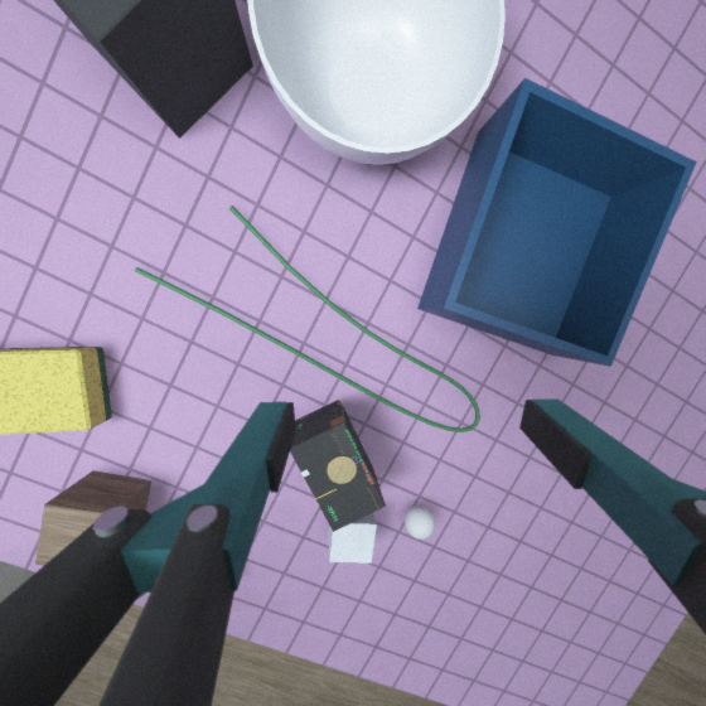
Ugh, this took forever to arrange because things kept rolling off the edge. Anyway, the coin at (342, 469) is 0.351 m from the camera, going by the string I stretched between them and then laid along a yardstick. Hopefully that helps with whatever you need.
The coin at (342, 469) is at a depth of 0.351 m.
